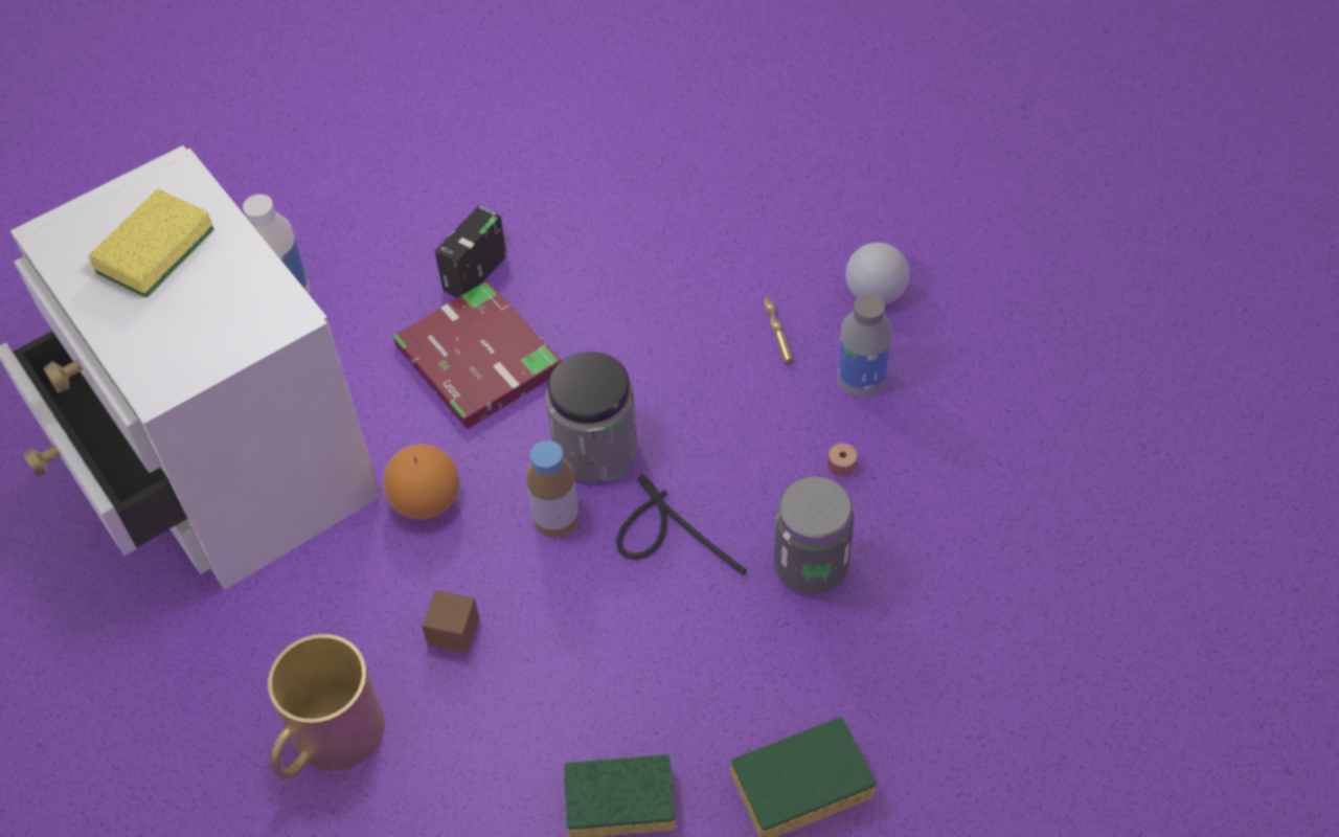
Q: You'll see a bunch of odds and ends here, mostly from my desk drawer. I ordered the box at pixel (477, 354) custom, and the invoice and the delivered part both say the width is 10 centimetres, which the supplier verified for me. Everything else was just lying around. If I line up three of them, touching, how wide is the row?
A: That comes to 30 centimetres.
